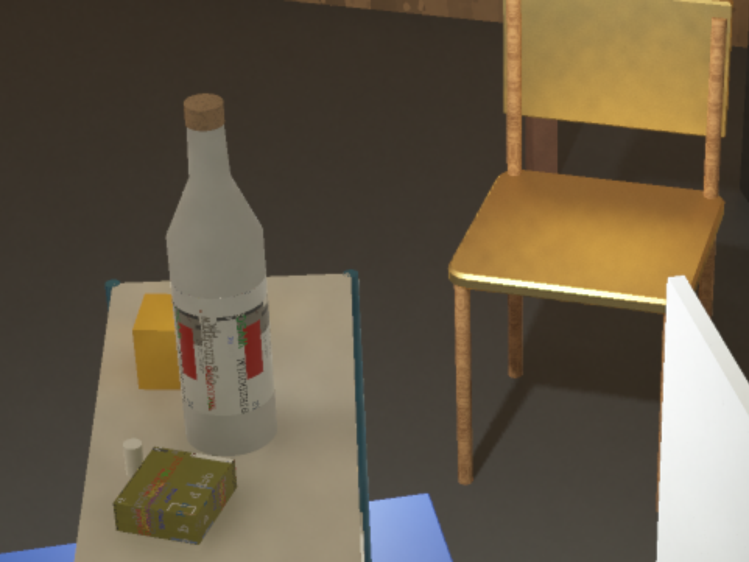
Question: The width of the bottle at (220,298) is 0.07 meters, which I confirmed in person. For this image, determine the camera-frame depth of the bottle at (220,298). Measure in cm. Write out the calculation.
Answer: Actual size ≈ 7.0 cm (from the question)
Edges: (170, 278), (265, 271)
Apparent size = sqrt((265 - 170)^2 + (278 - 271)^2) = 95 px
Focal length ≈ 2250 px
Depth = focal length * actual size / apparent size = 2250 * 7.0 / 95 = 165.8 cm
